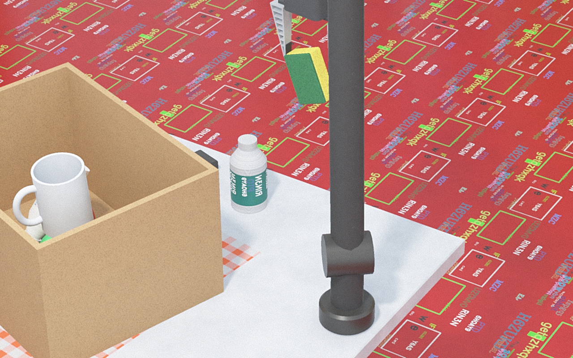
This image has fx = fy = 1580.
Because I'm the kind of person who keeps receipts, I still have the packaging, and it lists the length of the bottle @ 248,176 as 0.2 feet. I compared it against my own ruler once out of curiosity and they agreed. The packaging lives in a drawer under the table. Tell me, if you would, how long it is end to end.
0.2 feet.
